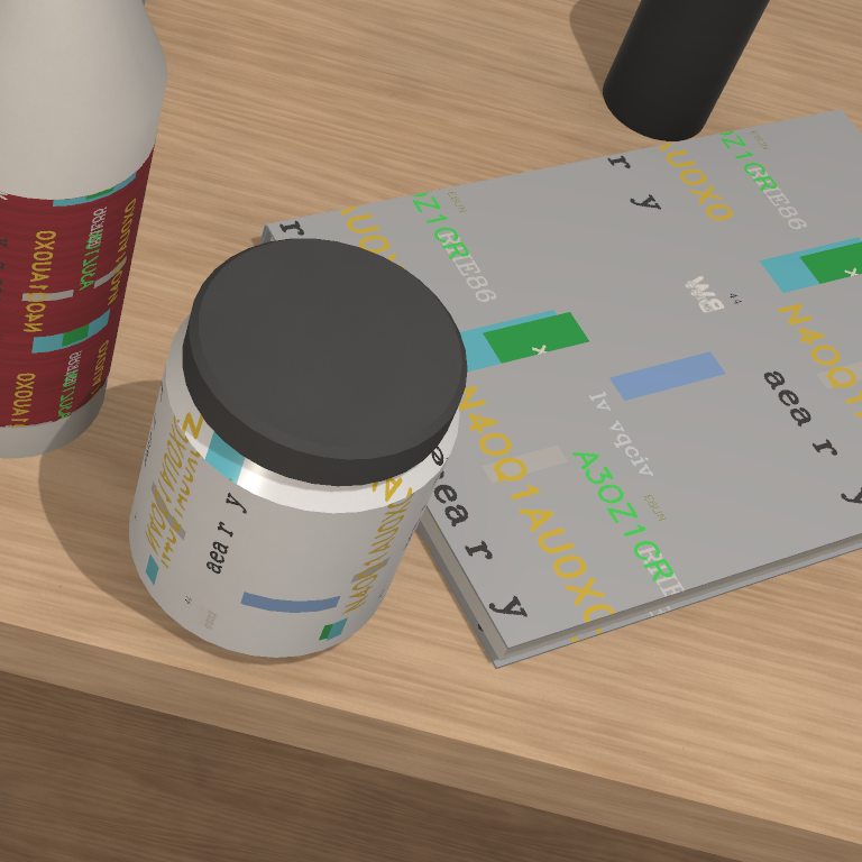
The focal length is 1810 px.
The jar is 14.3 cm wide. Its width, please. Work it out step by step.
Real size = 14.3 cm (from the question)
So the width is 14.3 cm.
